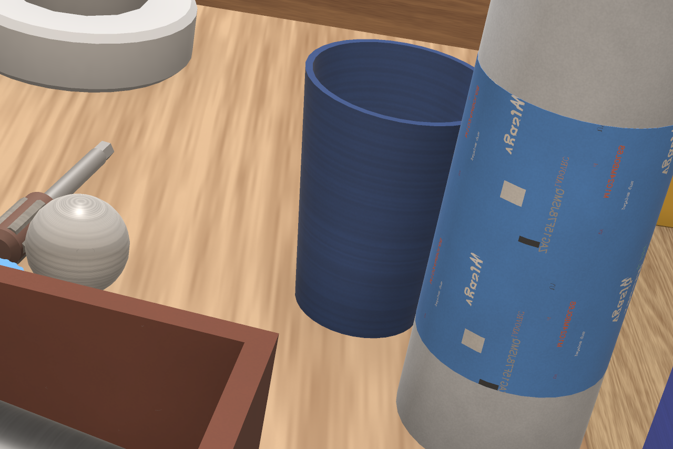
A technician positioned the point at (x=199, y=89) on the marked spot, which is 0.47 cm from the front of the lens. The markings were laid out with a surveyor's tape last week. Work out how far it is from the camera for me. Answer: Roughly 73.2 cm. The 0.47 cm figure must have the wrong number or unit.
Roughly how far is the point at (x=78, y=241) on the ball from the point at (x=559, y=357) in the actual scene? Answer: 19.5 cm.
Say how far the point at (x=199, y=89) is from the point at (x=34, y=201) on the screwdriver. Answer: 19 cm.
